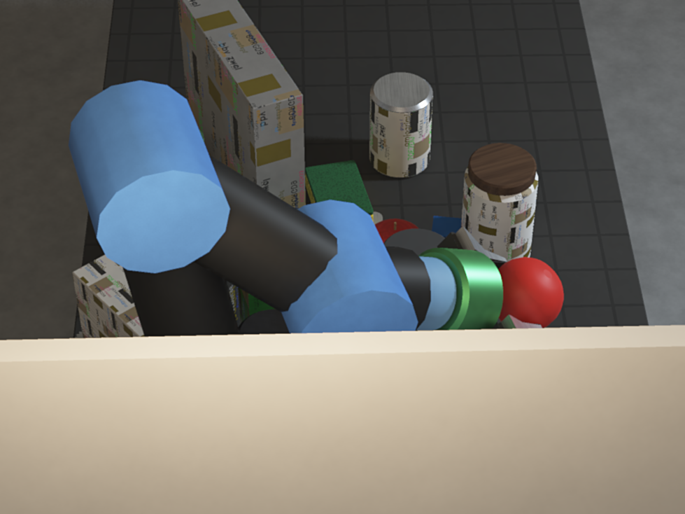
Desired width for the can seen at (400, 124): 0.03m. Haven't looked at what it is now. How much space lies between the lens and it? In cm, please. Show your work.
Actual span ≈ 7.1 cm
Edge pixels: (370, 124), (430, 125)
Span in the image = √((430 − 370)² + (125 − 124)²) = 60 px
Focal length ≈ 1660 px
Depth = focal length × actual span / span in the image = 1660 × 7.1 / 60 = 196.4 cm
